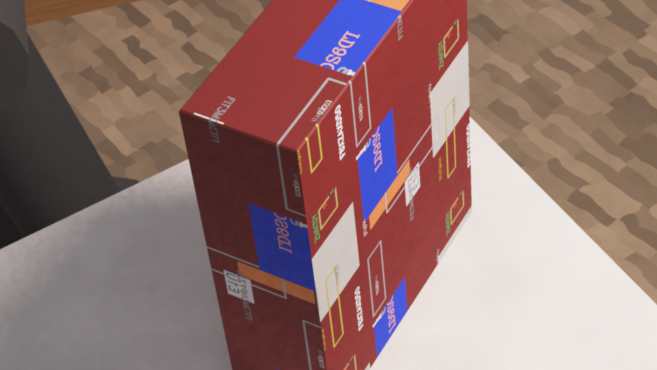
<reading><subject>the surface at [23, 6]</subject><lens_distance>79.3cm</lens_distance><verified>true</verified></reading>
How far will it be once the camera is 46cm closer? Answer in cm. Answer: 33.3cm
